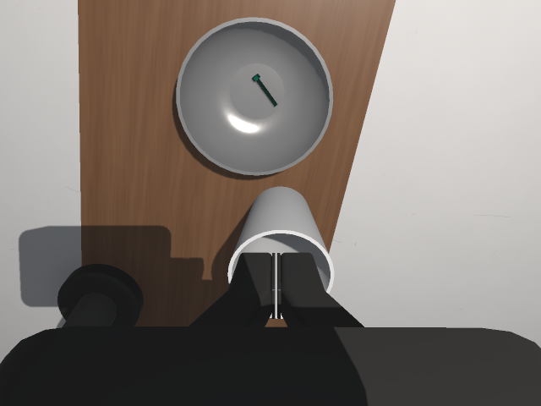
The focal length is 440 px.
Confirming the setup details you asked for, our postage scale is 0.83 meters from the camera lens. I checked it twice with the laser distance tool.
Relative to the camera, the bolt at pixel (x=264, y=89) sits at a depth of 0.39 meters.
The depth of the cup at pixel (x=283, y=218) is 0.35 meters.
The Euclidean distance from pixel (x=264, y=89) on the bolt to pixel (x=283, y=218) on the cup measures 0.12 meters.
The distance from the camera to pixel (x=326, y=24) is 0.38 meters.
